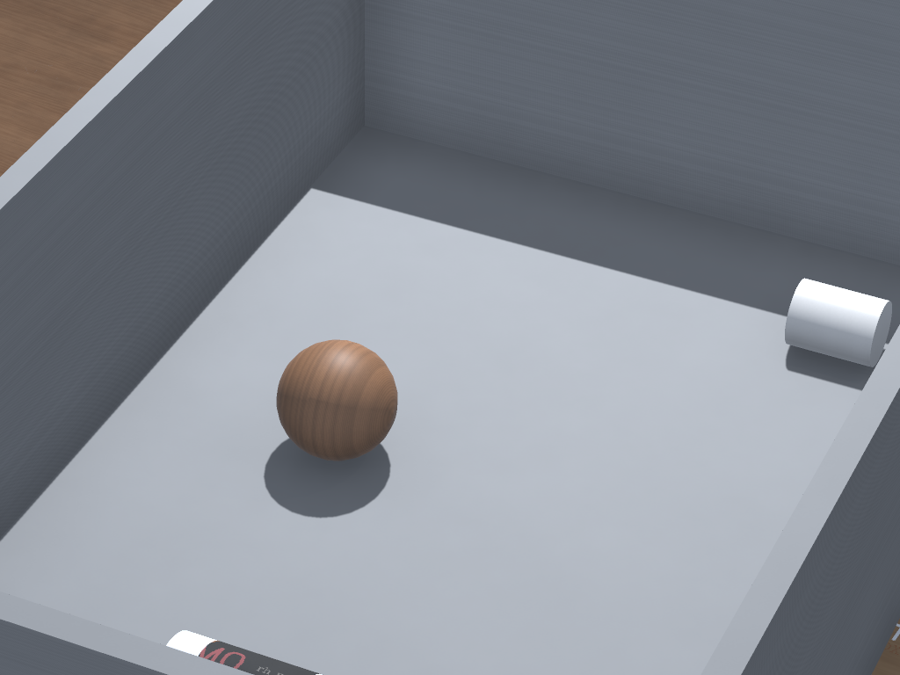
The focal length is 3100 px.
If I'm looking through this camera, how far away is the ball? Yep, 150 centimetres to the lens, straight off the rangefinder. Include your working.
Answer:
Distance ~ 150.0 cm (as stated)
There's nothing to calculate: the depth is 150.0 cm.
